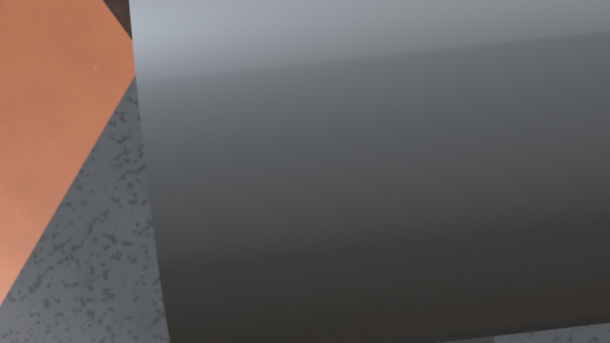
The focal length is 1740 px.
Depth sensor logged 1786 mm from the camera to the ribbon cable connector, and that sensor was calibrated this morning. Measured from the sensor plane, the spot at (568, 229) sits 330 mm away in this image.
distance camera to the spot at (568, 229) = 330 mm
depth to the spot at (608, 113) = 323 mm
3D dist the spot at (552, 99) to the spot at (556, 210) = 22 mm
